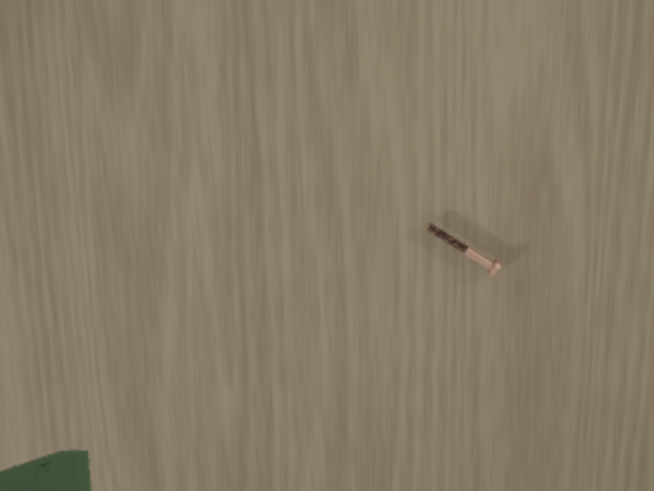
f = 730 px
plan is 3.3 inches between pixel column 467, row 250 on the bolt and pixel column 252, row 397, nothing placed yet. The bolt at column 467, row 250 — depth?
Around 9.1 inches
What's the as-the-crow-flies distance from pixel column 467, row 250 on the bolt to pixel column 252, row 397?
Around 3.5 inches
